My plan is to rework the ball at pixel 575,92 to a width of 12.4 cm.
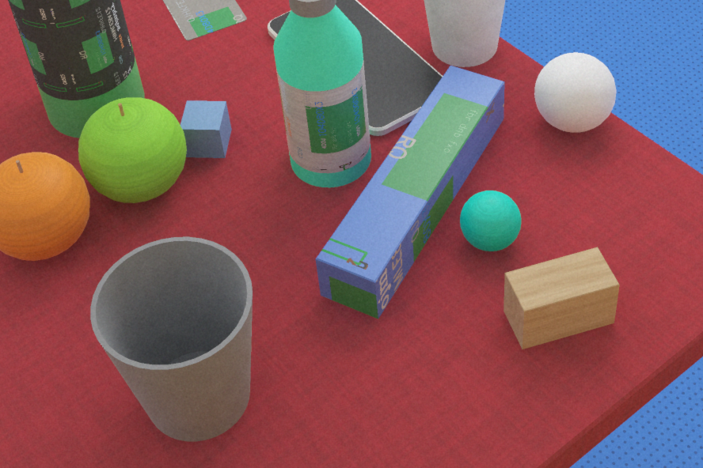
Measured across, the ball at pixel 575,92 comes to 5.5 cm.
